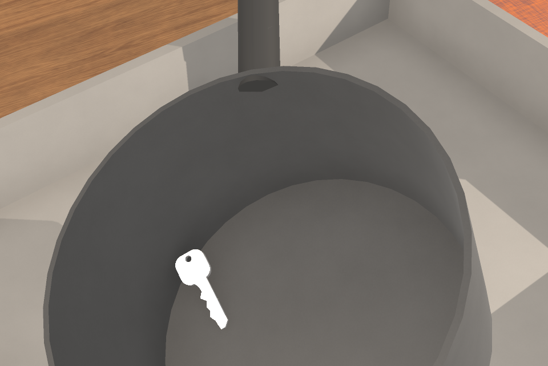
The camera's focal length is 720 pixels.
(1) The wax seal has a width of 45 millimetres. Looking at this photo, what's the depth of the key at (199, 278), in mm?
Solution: 431 millimetres
